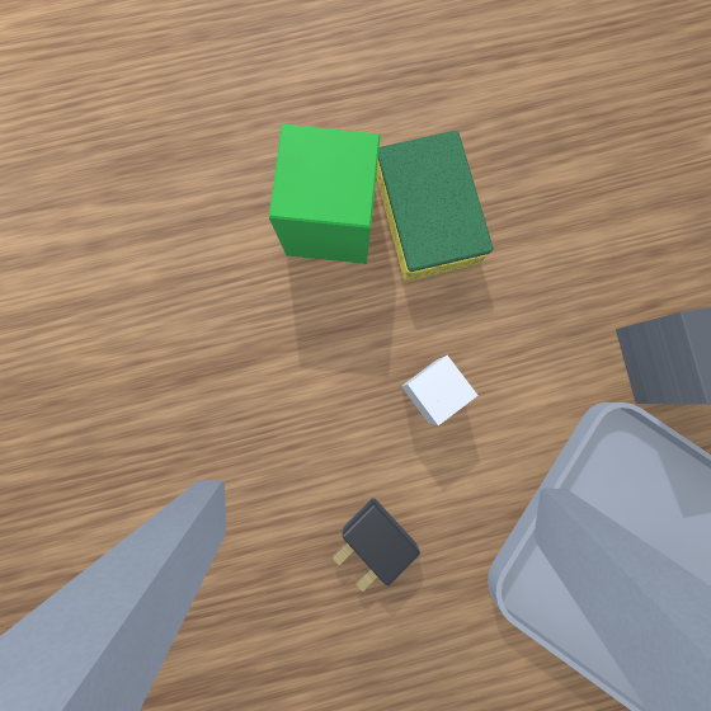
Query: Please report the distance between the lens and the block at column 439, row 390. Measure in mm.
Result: 230 millimetres
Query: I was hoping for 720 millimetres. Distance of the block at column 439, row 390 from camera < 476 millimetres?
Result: yes
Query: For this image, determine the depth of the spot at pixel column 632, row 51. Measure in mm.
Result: 294 millimetres
